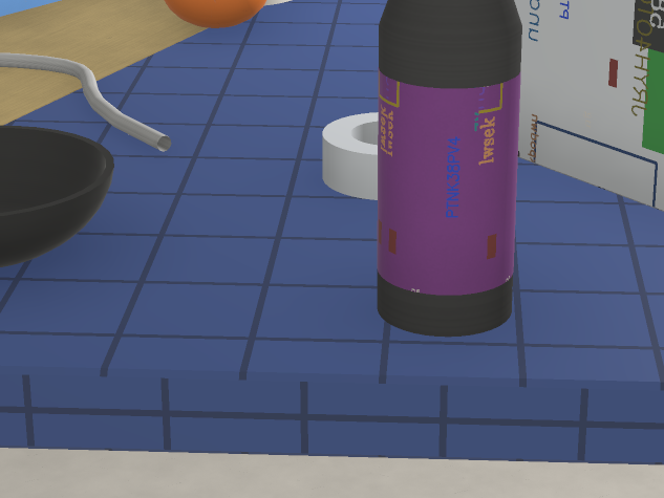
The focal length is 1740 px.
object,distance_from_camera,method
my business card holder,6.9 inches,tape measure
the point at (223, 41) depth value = 35.6 inches
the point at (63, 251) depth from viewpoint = 25.3 inches
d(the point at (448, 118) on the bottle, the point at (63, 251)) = 6.8 inches
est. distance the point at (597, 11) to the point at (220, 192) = 6.5 inches
